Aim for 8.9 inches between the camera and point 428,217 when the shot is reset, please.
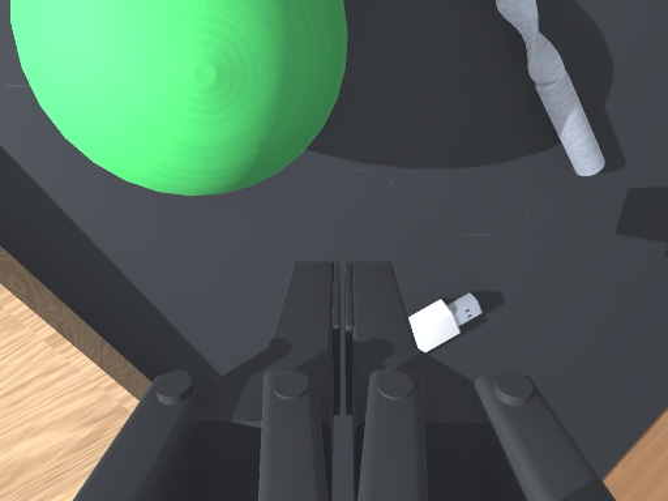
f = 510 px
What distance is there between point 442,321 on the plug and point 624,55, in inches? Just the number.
4.7
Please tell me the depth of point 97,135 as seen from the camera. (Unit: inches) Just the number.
3.6
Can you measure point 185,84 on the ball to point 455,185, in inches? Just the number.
5.1
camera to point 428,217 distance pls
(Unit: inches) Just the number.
7.7
